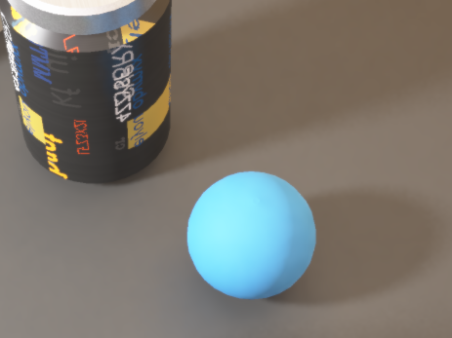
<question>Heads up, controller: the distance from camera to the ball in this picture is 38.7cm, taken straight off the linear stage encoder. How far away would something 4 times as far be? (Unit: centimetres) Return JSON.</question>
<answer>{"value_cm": 154.8}</answer>
